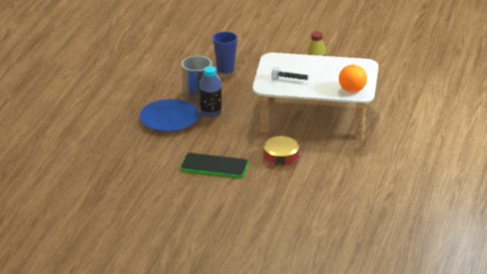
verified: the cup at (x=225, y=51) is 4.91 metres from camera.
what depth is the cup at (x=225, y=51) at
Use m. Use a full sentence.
The camera is separated from the cup at (x=225, y=51) by 4.91 metres.
